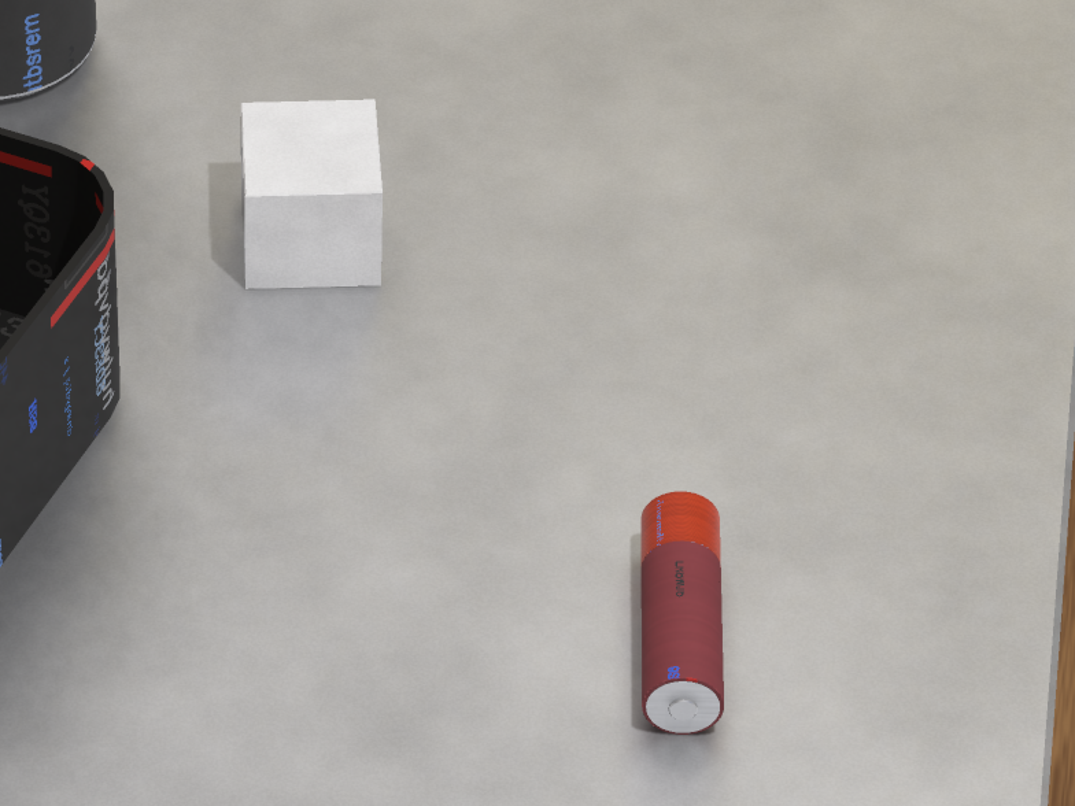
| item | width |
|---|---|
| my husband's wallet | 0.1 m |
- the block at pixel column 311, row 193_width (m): 0.04
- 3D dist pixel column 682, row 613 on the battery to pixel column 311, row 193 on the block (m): 0.18
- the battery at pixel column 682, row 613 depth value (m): 1.21
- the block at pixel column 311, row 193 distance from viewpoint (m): 1.32
